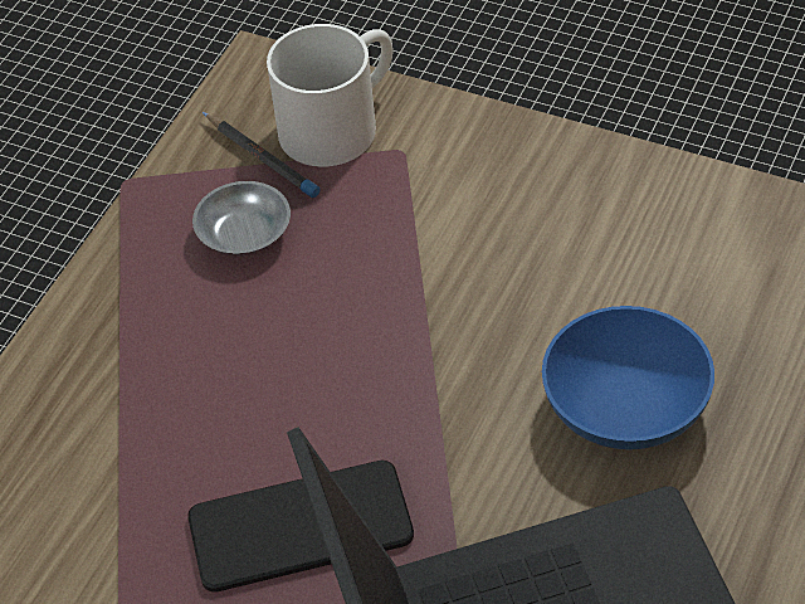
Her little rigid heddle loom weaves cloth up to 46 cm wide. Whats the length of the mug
That's around 11 cm.
